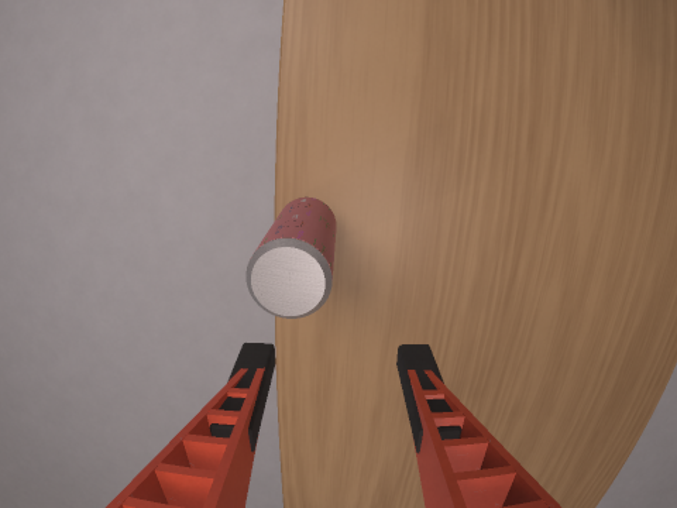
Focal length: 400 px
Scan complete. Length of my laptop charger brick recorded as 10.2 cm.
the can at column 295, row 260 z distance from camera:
23.2 cm
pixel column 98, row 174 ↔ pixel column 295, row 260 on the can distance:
98 cm
